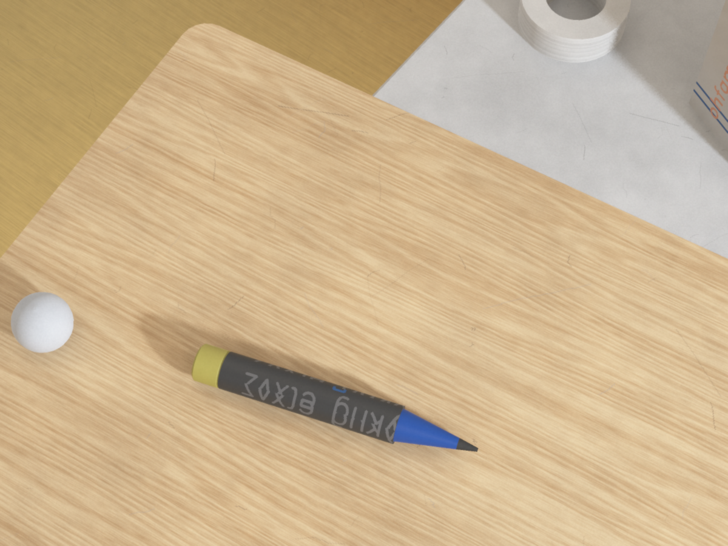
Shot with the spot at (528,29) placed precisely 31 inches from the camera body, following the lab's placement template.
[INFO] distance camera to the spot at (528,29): 31 inches
